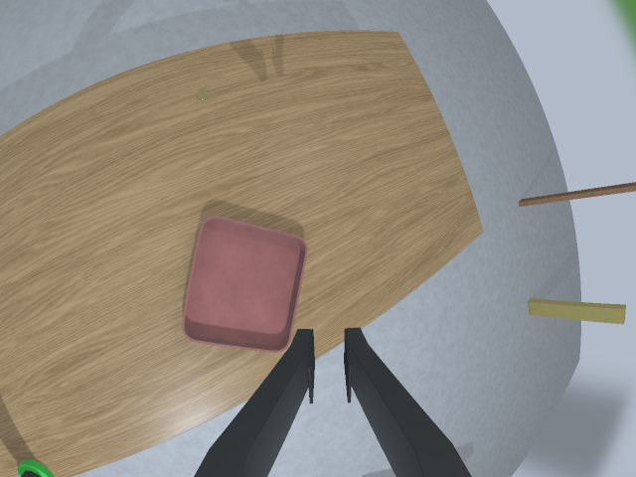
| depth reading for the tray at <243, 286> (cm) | 41.7 |
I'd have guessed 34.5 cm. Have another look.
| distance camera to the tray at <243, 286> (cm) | 41.7 |
